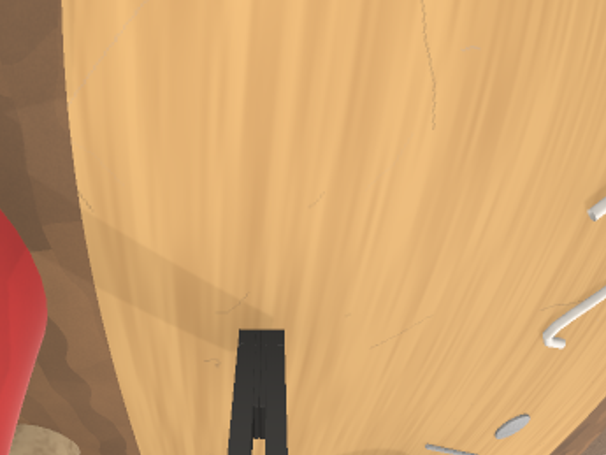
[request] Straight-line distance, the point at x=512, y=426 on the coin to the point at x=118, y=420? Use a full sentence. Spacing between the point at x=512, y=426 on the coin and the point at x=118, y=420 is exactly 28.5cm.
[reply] The direct distance between the point at x=512, y=426 on the coin and the point at x=118, y=420 works out to 28.5cm.
